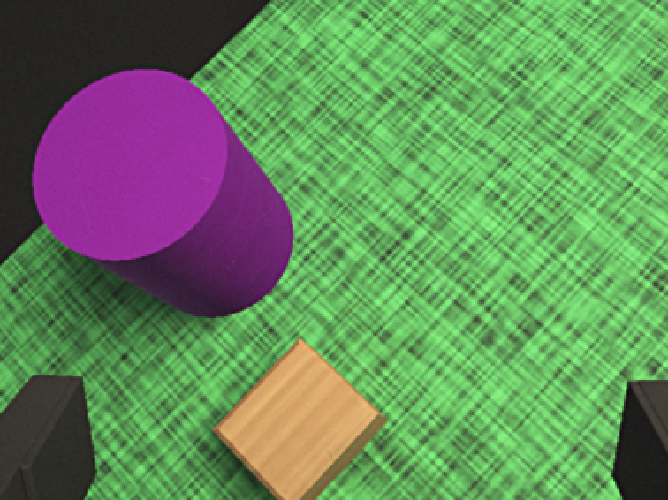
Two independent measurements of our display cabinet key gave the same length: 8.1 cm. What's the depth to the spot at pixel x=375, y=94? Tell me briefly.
Somewhere near 24.5 cm.
